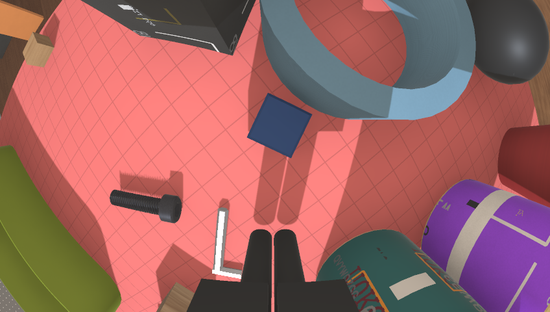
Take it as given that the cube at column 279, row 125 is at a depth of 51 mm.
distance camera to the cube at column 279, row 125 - 51 mm
